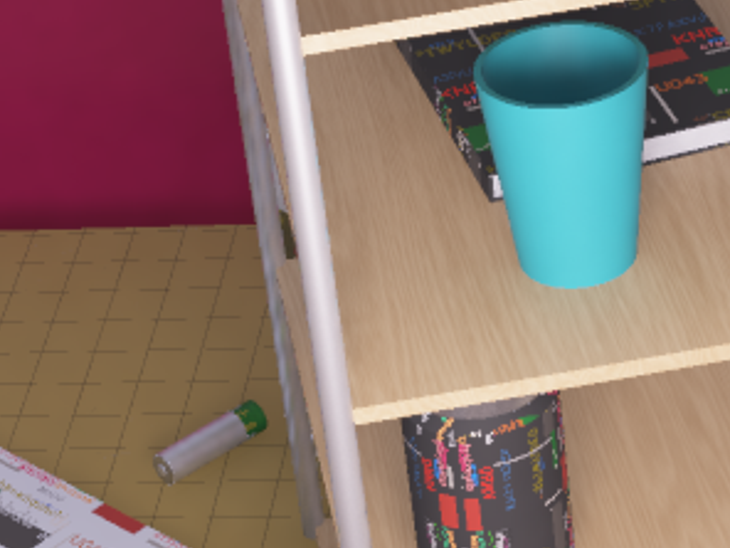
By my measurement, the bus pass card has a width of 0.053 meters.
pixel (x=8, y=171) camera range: 2.1 meters
